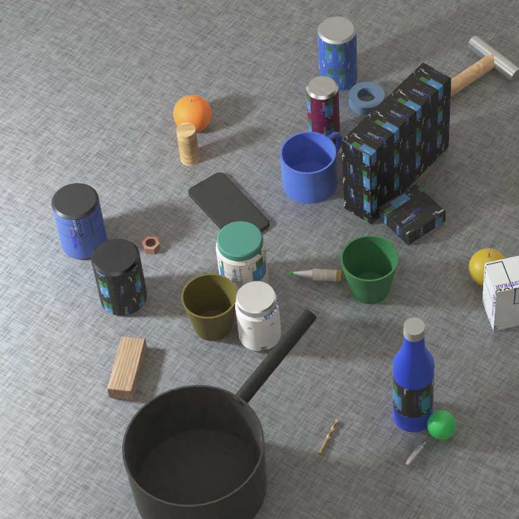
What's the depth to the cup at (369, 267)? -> 2.75 m
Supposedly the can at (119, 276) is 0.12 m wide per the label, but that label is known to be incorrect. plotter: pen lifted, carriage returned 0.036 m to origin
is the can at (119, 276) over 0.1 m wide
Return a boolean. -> False
